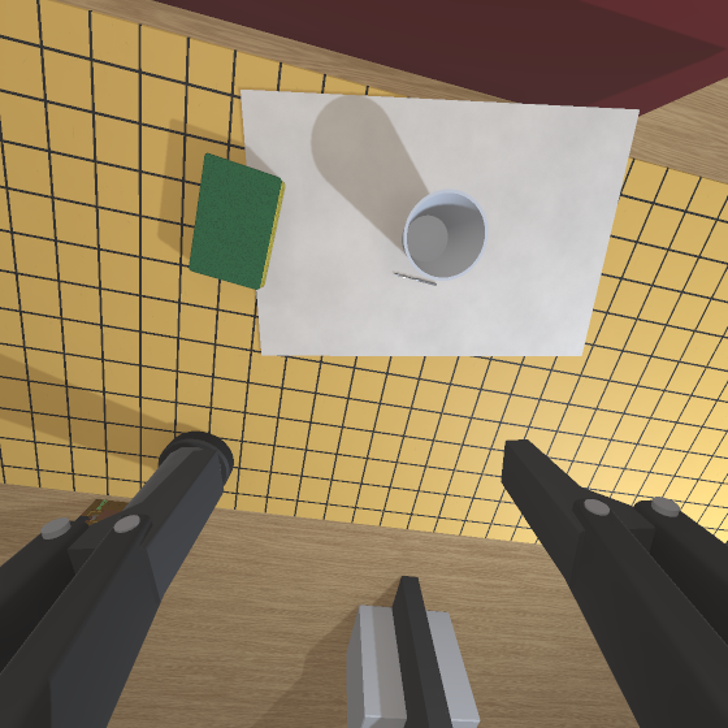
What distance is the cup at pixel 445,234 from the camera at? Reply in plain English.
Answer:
Roughly 38.4 centimeters.
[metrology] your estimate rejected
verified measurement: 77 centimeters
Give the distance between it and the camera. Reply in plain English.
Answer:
77 centimeters, going by the figure you gave.
